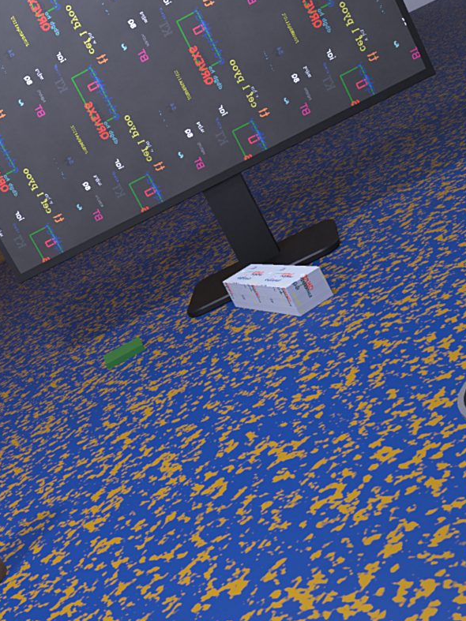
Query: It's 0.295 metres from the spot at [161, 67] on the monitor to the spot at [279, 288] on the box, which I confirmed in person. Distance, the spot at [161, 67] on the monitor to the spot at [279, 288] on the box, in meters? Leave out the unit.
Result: 0.295
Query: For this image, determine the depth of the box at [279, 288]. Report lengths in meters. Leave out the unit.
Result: 0.815
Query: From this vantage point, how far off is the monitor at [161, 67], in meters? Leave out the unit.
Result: 0.972
